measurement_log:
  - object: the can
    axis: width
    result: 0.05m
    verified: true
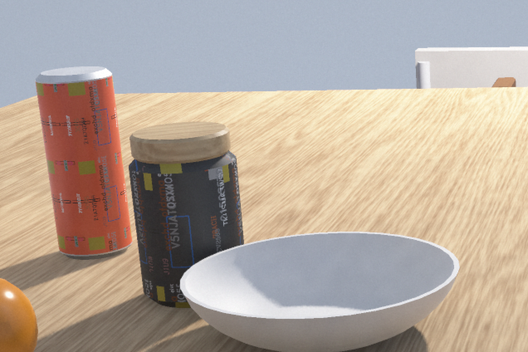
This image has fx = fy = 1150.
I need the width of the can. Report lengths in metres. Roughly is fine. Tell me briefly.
0.05m

